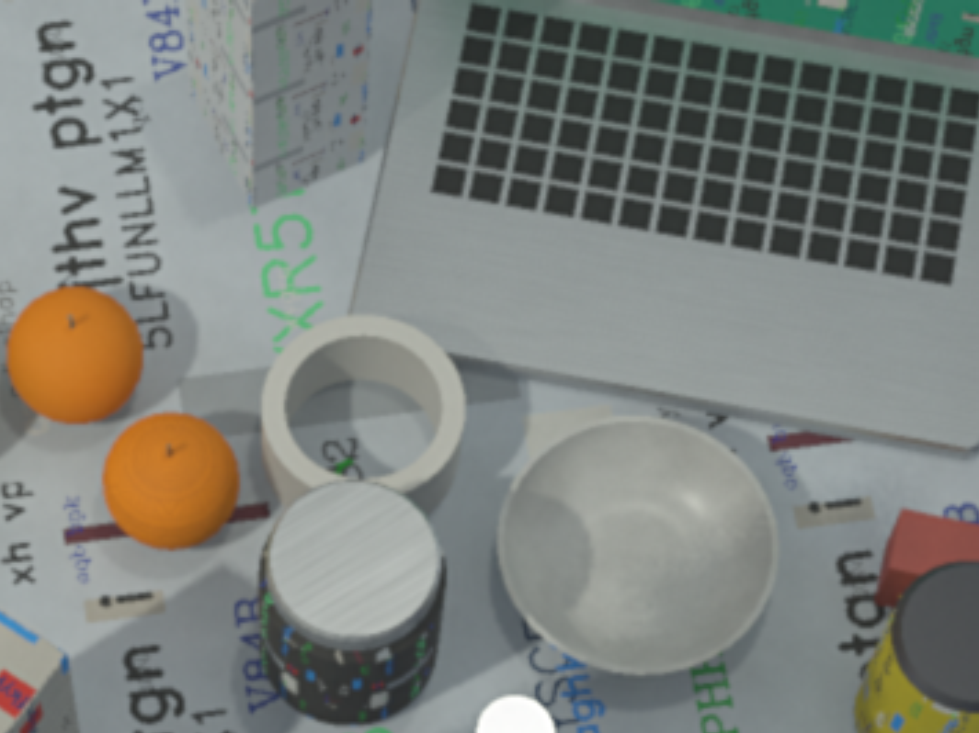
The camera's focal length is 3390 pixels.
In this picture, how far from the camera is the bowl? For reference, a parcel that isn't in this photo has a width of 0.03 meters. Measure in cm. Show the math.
Actual span ≈ 13.2 cm
Edge pixels: (543, 450), (734, 641)
Apparent span = √((734 − 543)² + (641 − 450)²) = 270 px
Distance = focal length × actual span ÷ apparent span = 3390 × 13.2 ÷ 270 = 165.7 cm
